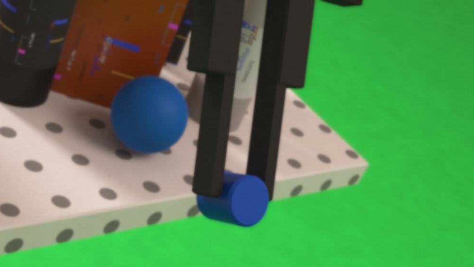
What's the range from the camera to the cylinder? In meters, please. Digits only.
0.433

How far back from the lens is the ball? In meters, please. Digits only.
0.74

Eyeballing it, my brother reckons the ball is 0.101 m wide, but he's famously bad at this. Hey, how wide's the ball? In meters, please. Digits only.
0.065

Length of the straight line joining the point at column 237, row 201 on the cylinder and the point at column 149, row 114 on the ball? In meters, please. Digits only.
0.326

